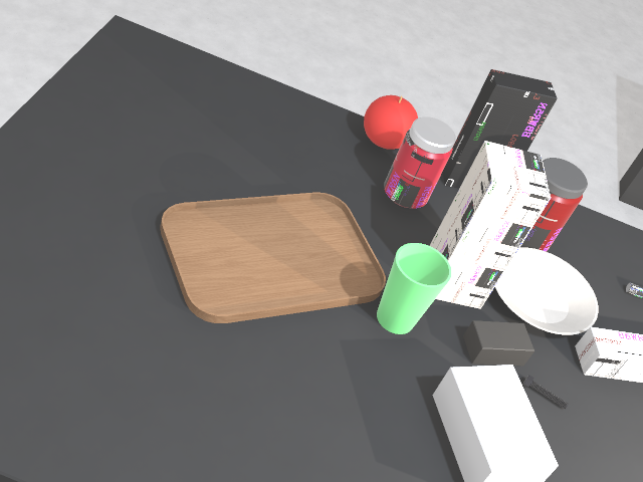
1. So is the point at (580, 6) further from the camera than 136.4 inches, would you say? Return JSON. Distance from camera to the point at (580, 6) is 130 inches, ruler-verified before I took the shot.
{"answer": false}
